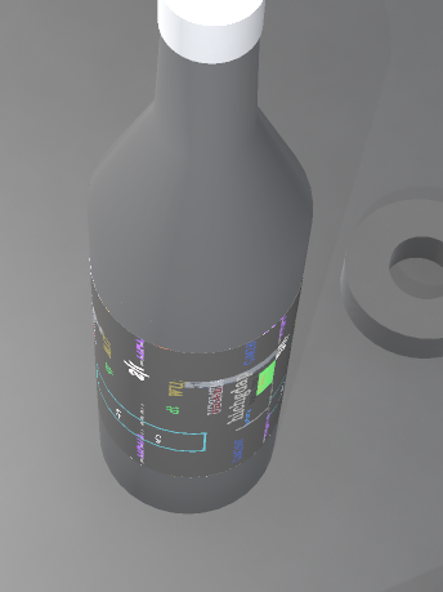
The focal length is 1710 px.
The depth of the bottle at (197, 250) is 21.5 inches.
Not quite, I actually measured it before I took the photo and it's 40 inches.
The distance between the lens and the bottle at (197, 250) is 40 inches.
